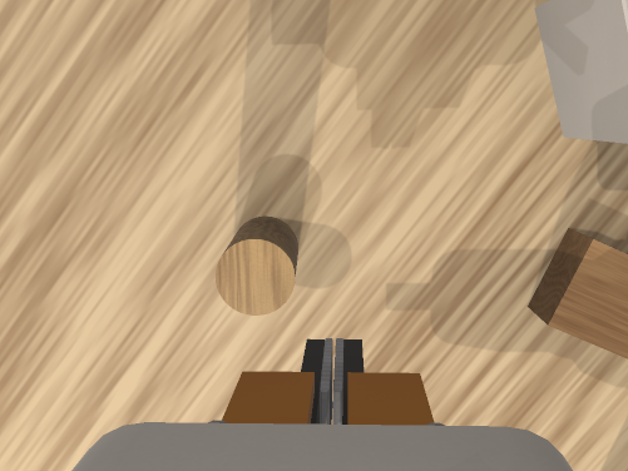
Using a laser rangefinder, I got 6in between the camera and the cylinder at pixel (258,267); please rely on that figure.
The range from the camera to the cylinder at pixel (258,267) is 6in.
